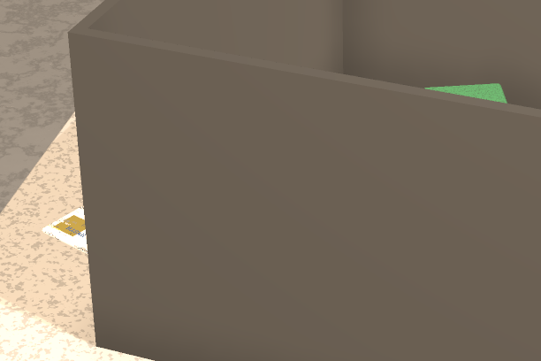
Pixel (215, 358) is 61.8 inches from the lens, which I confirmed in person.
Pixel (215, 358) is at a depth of 61.8 inches.
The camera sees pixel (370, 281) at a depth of 57.8 inches.
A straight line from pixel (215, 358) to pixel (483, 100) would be 13.5 inches long.
